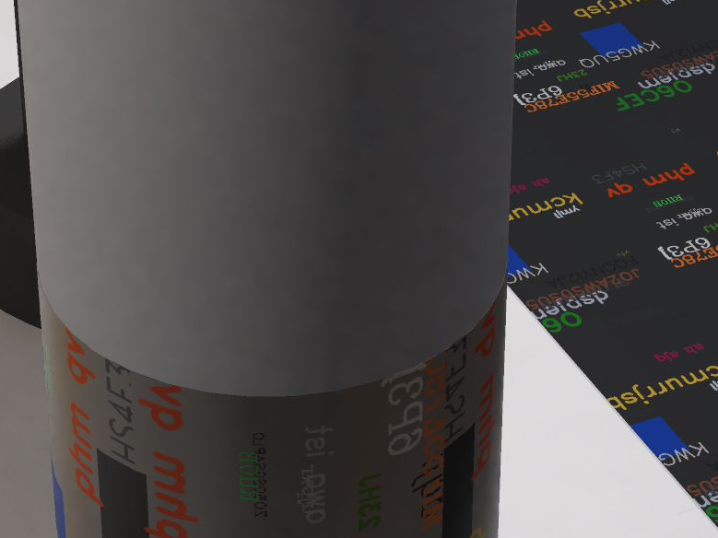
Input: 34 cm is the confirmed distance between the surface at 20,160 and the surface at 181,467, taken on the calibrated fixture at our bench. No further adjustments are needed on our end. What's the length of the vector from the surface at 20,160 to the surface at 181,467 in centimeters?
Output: Based on your figure, 34 cm.
